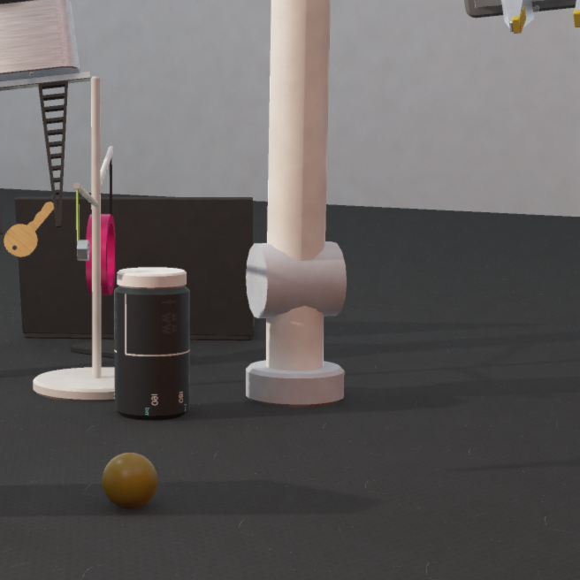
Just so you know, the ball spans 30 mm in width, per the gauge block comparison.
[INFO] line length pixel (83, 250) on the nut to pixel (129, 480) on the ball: 279 mm
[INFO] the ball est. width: 30 mm
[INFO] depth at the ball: 828 mm
